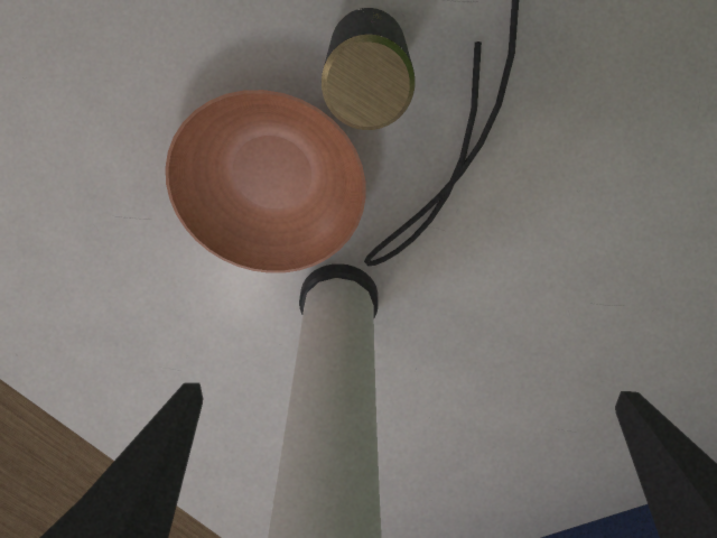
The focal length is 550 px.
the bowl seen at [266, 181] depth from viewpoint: 551 mm
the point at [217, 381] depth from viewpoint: 714 mm
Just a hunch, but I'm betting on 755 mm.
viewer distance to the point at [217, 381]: 714 mm
